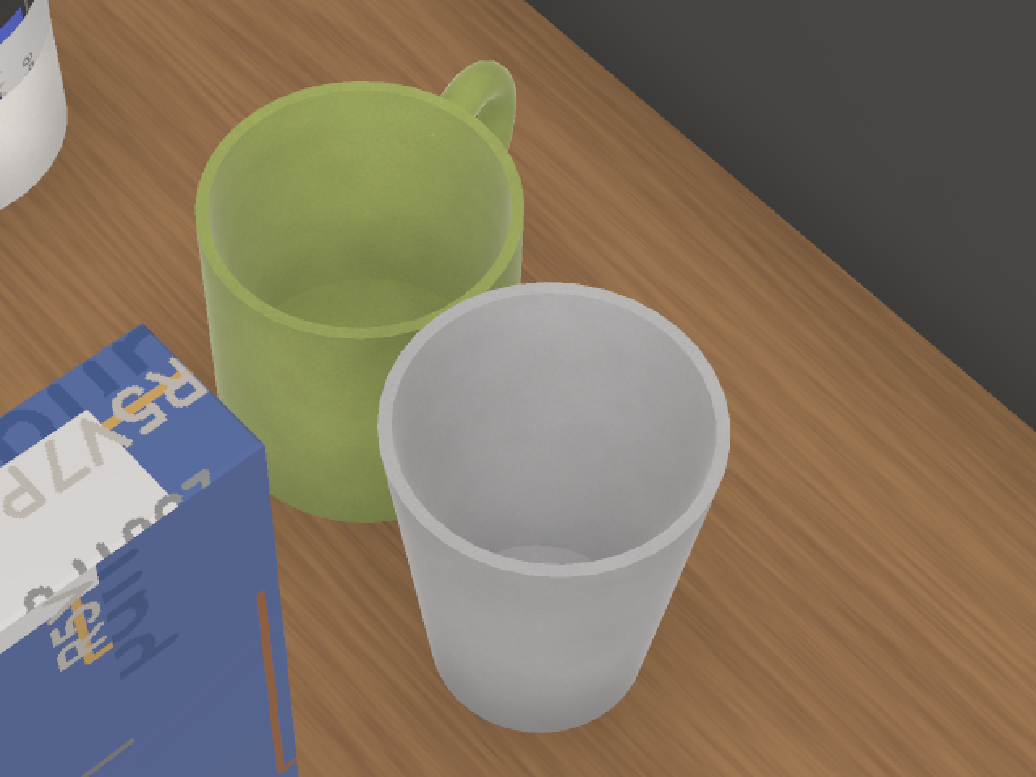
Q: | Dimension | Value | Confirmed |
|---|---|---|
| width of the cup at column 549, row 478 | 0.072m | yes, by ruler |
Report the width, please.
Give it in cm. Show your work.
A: True span ≈ 7.2 cm (as stated)
No estimate is needed, so the answer is 7.2 cm.
